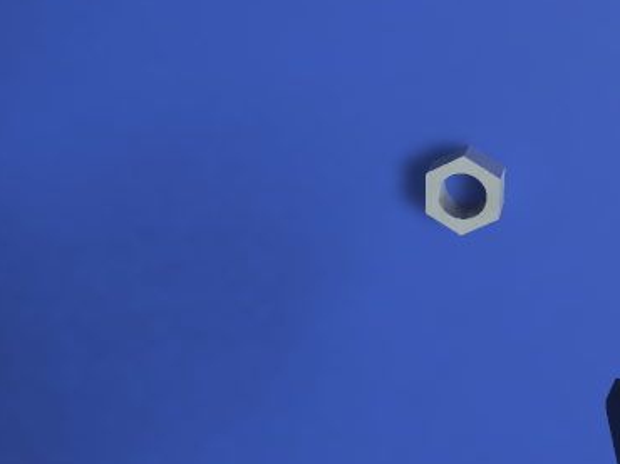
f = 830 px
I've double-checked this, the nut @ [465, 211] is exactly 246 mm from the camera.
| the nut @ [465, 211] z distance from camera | 246 mm |
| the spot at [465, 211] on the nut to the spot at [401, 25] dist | 57 mm |
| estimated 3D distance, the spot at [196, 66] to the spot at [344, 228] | 69 mm |
